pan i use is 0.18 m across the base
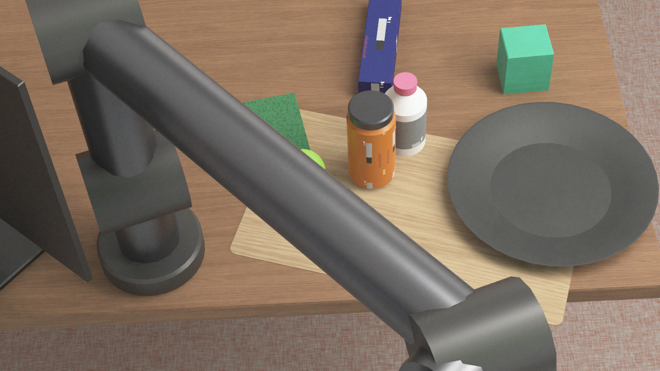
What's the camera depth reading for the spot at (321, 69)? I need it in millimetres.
approximately 1716 millimetres
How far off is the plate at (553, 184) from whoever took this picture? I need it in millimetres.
approximately 1567 millimetres
